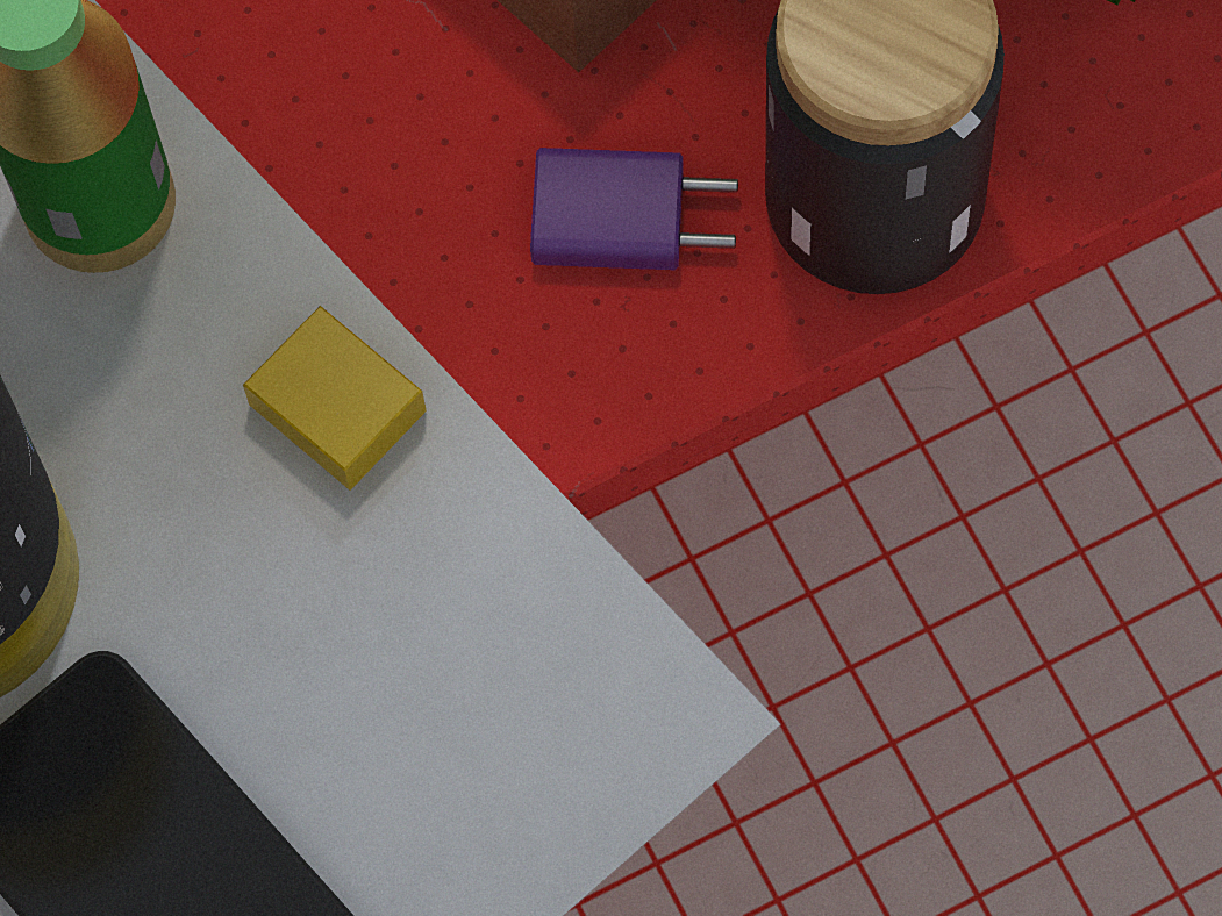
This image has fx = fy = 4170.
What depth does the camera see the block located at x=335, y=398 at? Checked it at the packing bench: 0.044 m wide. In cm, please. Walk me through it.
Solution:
True size = 4.4 cm (your figure)
Edge pixels: (278, 348), (392, 445)
Size in the image = √((392 - 278)² + (445 - 348)²) = 150 px
Distance from the camera = focal length × true size / size in the image = 4170 × 4.4 / 150 = 122.3 cm
